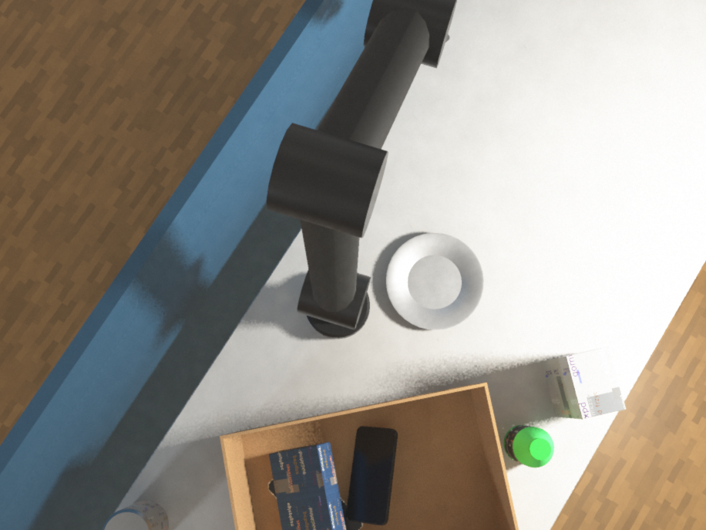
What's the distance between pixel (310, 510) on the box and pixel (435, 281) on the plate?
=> 41 centimetres
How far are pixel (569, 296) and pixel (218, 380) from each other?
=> 58 centimetres
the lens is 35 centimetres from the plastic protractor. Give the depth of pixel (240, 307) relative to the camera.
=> 180 centimetres
